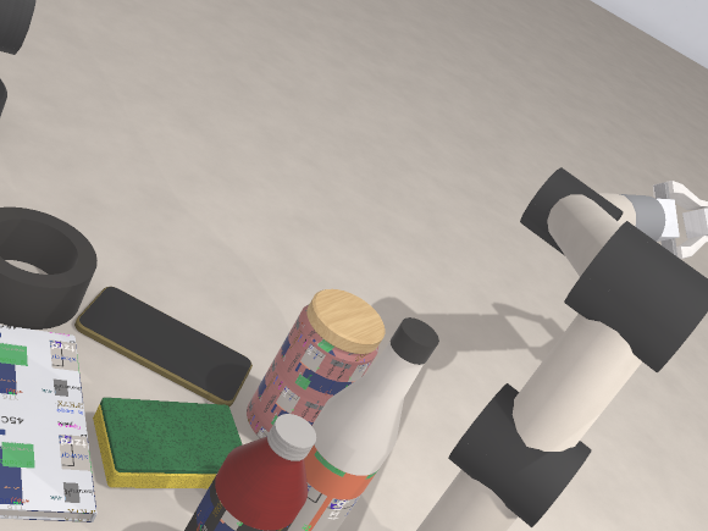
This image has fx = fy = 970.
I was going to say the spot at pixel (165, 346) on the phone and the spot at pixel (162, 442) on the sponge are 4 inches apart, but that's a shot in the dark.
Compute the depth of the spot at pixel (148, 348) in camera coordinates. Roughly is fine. ~35 inches.
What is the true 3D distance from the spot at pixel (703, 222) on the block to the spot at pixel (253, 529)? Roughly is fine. ~27 inches.
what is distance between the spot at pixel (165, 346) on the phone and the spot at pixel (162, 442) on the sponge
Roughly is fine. ~5 inches.
